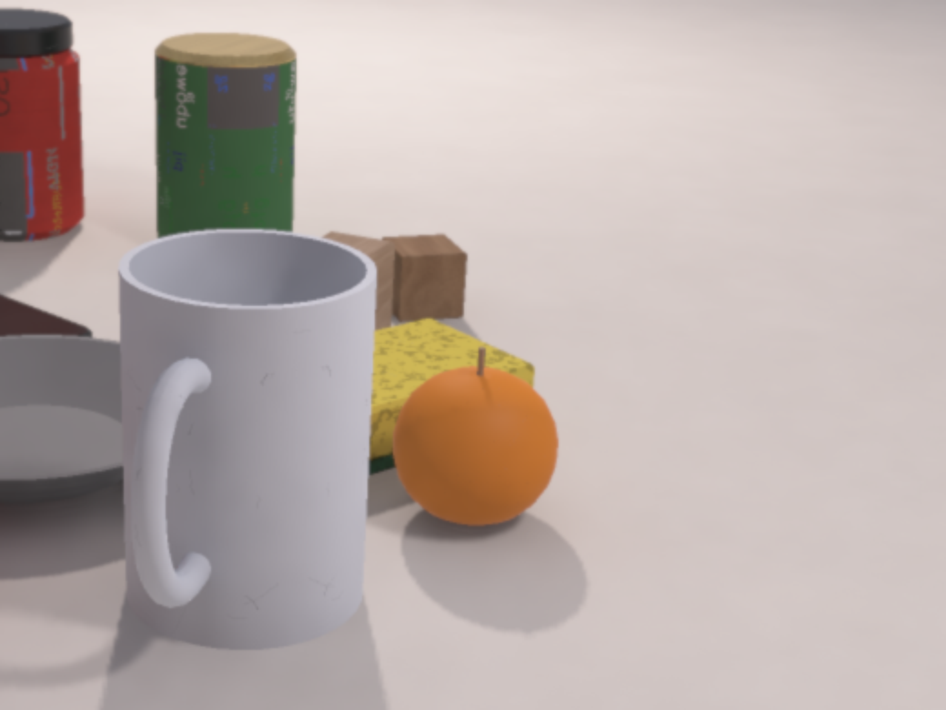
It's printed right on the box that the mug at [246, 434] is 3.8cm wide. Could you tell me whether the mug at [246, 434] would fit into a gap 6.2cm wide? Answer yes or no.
yes
